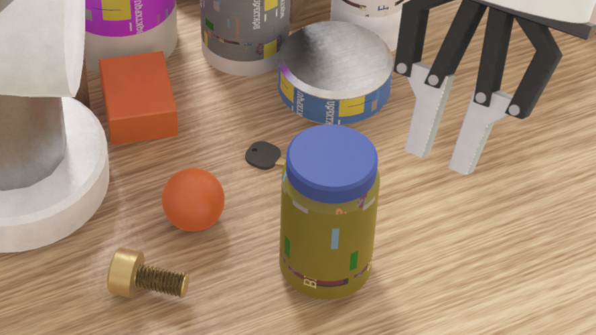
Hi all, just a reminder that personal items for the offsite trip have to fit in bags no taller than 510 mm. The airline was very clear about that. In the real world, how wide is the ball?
Something like 42 mm.
